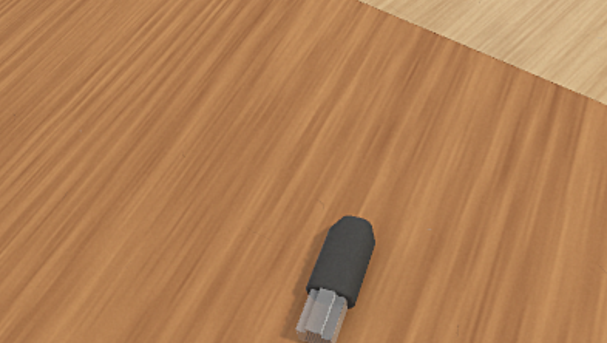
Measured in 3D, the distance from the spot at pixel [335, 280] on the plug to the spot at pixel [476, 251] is 2 inches.
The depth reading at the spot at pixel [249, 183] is 9.4 inches.
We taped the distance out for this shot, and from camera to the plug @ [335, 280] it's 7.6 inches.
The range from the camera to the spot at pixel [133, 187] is 9.7 inches.
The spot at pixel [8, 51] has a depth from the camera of 12.9 inches.
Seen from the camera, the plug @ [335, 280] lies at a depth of 7.6 inches.
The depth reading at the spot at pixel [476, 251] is 8.2 inches.
